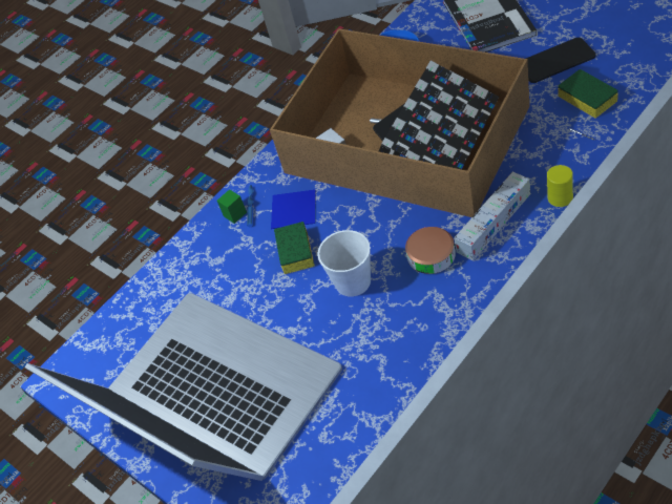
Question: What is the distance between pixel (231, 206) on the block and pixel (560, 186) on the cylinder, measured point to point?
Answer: 0.6 m

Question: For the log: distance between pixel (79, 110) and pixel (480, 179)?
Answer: 2.12 m

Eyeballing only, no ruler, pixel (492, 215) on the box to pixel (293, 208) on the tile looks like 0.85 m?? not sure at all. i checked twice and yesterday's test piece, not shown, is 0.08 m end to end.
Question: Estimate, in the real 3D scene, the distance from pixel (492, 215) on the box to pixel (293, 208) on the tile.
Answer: 0.39 m

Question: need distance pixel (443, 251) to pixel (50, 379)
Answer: 0.68 m

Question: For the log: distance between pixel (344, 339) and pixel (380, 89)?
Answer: 0.61 m

